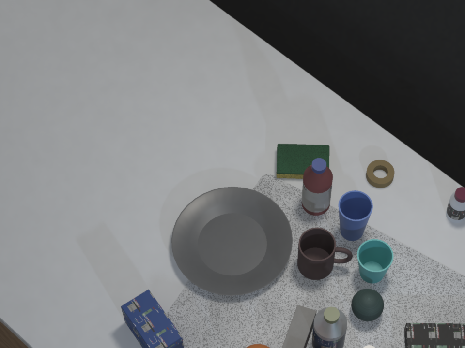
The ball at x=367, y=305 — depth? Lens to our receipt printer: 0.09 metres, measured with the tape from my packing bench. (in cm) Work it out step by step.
Actual size ≈ 6.5 cm
Endpoints: (351, 304), (383, 304)
Apparent size = 383 - 351 = 32 px
Focal length ≈ 1170 px
Distance from the camera = focal length · actual size / apparent size = 1170 · 6.5 / 32 = 237.7 cm
